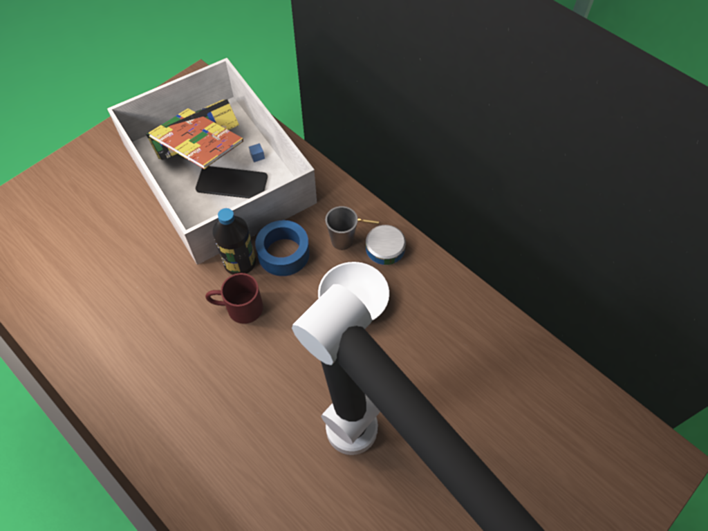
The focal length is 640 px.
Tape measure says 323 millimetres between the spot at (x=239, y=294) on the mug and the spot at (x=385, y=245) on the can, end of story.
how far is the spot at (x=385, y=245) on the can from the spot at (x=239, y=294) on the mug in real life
323 millimetres
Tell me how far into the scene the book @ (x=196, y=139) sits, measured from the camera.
Approx. 1407 millimetres
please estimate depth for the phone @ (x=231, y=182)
Approx. 1464 millimetres
